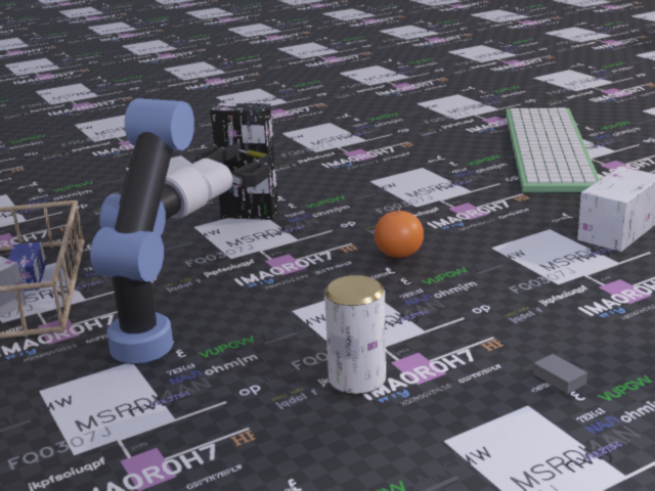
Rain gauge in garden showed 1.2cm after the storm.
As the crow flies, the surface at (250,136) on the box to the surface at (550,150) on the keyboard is 58cm.
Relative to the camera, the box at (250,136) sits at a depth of 146.1cm.
